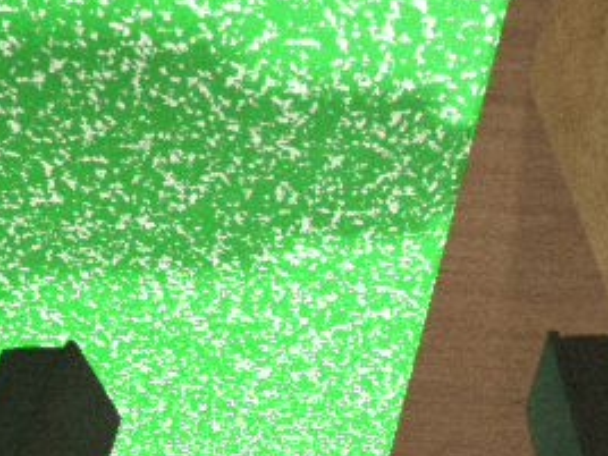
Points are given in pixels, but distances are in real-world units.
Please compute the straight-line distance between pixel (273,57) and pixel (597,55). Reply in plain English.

~71.4cm

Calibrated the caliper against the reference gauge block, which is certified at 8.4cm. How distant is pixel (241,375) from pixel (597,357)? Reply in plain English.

Around 13.6cm.

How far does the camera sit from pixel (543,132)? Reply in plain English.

104.5cm, roughly.

